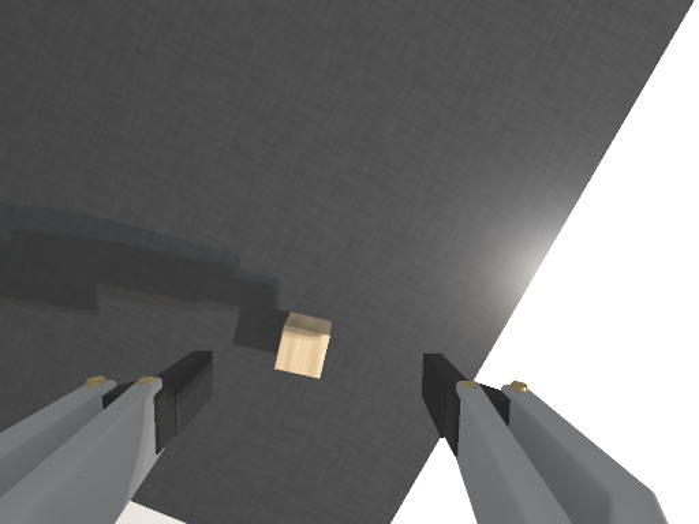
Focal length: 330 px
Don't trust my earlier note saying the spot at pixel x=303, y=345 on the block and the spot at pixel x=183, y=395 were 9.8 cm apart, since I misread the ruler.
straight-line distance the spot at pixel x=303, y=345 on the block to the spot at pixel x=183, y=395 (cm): 7.4
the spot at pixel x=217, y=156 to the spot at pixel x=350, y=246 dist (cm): 9
